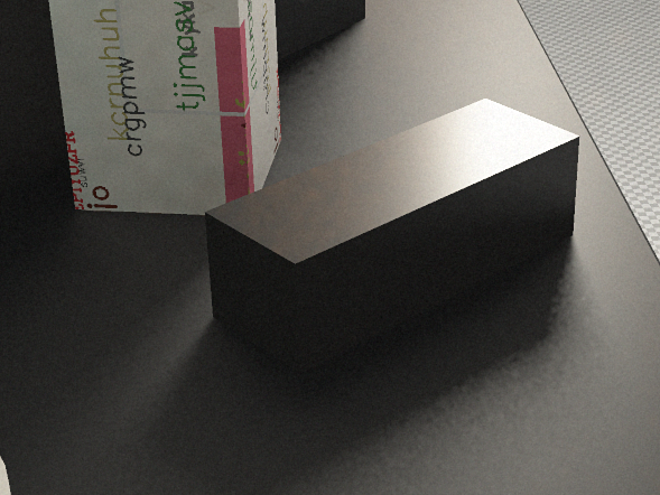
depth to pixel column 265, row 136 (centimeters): 61.2
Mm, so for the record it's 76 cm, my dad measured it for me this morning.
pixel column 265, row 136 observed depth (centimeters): 76
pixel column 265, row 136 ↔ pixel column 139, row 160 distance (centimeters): 7.2
